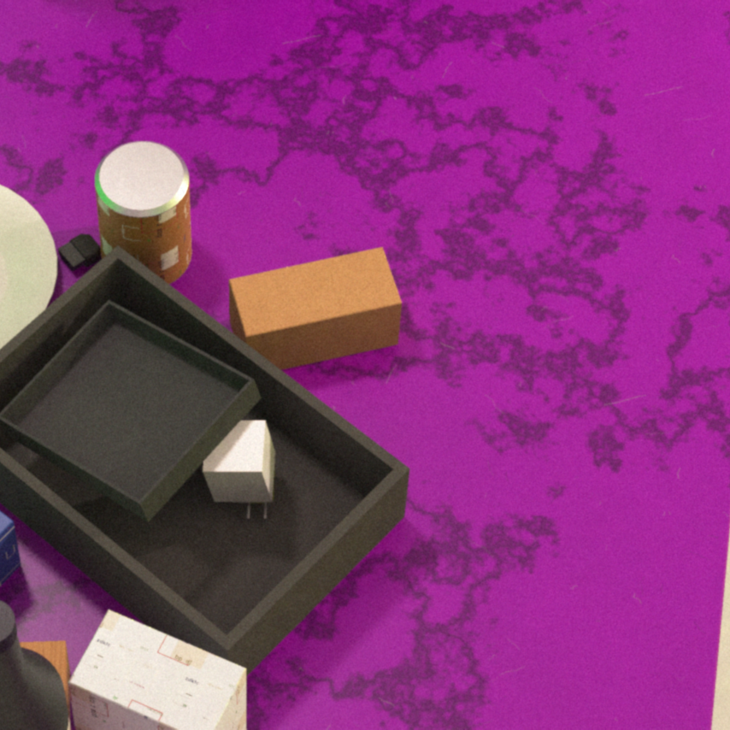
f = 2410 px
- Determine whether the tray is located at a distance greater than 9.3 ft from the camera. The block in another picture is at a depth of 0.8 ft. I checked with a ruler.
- no
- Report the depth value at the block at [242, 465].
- 5.8 ft or so.
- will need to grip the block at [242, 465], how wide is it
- It measures about 0.2 ft.
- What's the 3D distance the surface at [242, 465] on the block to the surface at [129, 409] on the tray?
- About 0.3 ft.
